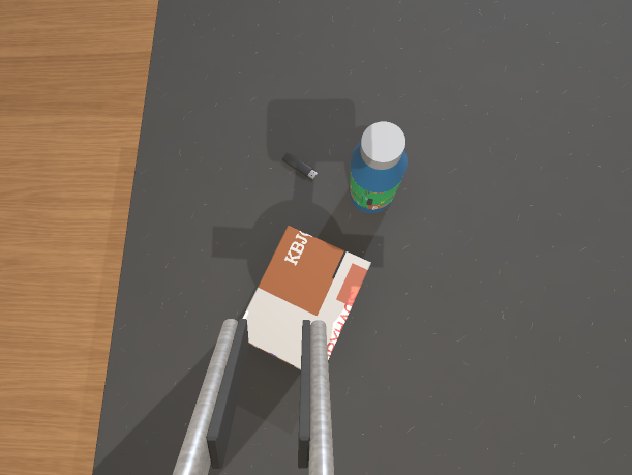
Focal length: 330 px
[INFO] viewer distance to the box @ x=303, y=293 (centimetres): 27
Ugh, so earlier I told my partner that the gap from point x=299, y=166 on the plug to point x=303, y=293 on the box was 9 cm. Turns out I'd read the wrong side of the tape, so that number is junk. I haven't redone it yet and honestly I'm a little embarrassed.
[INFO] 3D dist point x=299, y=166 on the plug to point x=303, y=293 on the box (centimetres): 14
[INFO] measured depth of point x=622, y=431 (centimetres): 27
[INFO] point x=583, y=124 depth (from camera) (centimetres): 32
